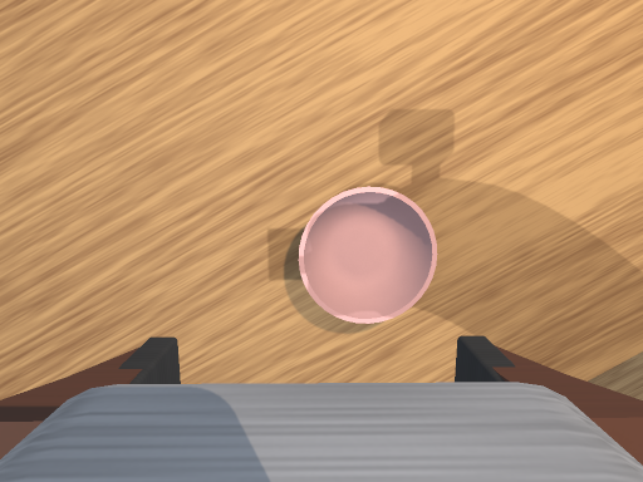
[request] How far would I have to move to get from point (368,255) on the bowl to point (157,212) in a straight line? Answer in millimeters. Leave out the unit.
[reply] 135
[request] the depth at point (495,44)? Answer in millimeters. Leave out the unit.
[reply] 224
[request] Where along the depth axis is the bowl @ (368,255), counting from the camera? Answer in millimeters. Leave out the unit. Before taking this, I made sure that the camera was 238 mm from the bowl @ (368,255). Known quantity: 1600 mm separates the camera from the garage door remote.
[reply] 238
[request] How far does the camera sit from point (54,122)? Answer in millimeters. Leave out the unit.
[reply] 217
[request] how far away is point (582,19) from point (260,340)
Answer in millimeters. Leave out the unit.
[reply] 285
